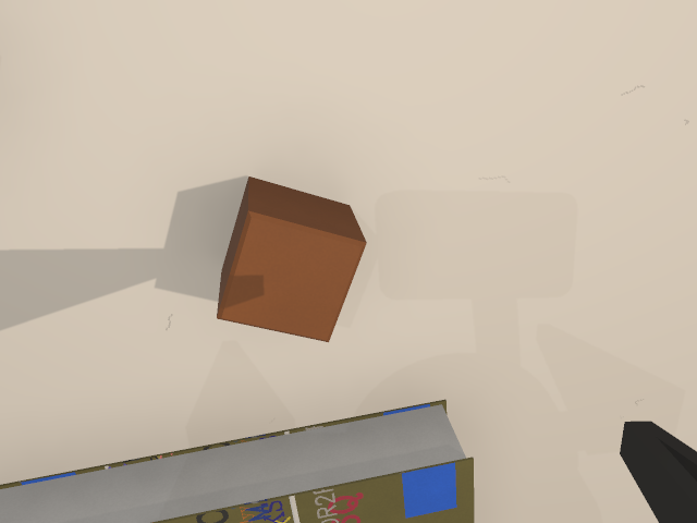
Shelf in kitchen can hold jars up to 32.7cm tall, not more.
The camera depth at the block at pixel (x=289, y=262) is 17cm.
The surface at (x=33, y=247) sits 19.4cm from the camera.
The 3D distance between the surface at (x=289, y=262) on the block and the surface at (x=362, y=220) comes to 4.5cm.
